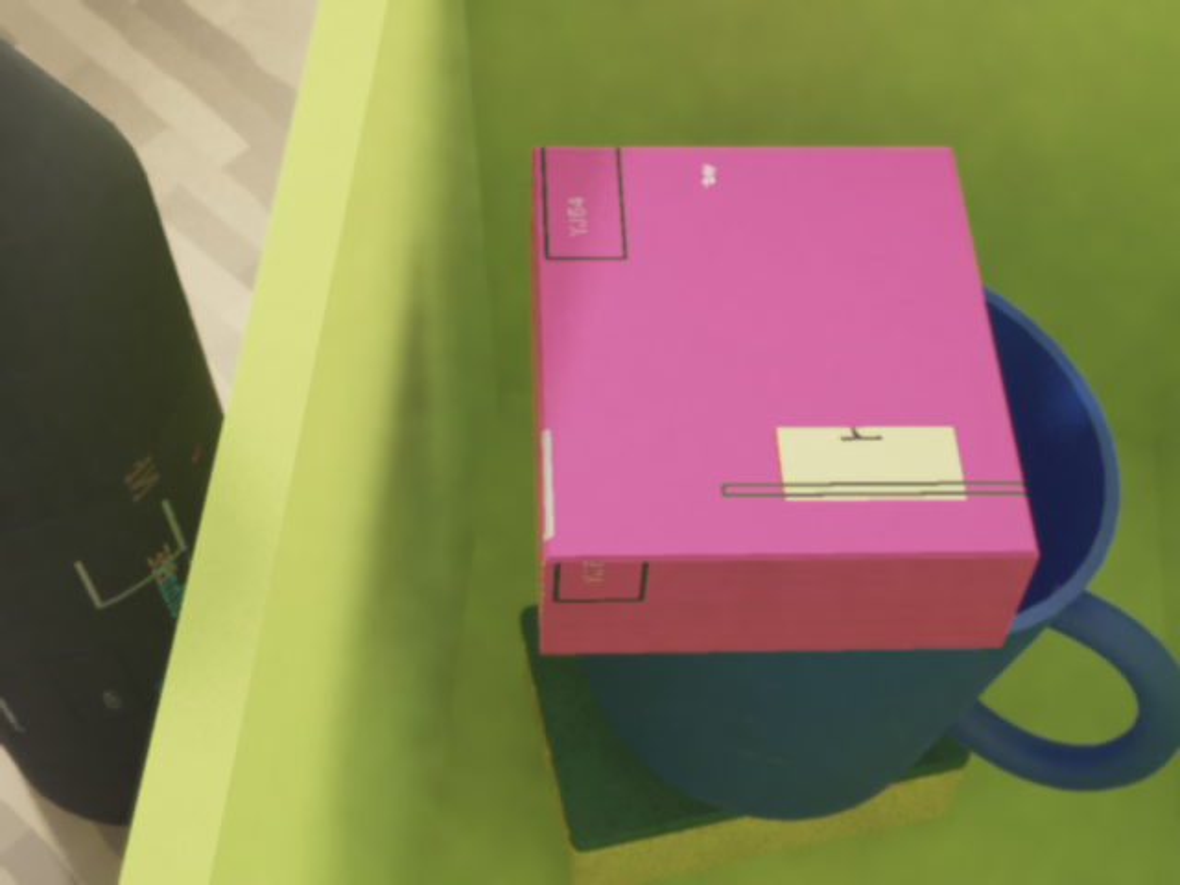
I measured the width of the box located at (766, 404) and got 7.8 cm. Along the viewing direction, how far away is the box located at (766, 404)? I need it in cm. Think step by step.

Real size: about 7.8 cm, as given
Endpoints: (533, 401), (1001, 394)
Apparent size = sqrt((1001 - 533)^2 + (401 - 394)^2) = 468 px
Focal length: about 1910 px
Distance = focal length * real size / apparent size = 1910 * 7.8 / 468 = 31.8 cm
